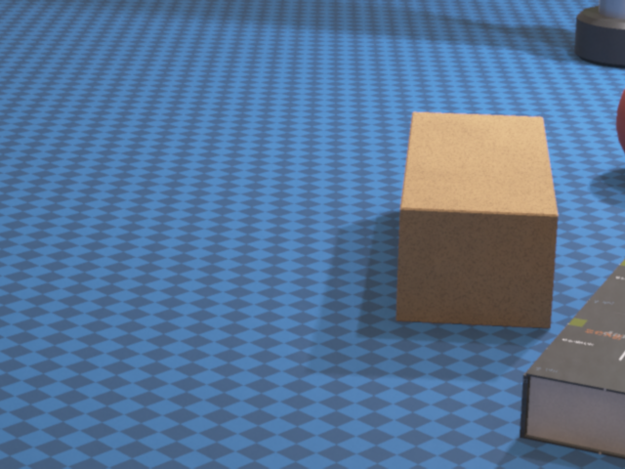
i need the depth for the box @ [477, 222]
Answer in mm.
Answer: Its depth is about 764 mm.
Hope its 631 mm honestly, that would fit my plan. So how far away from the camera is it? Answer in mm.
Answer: About 764 mm from the camera.
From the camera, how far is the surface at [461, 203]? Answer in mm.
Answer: Estimated at 772 mm.
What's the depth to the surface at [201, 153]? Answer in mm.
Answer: 1039 mm, roughly.
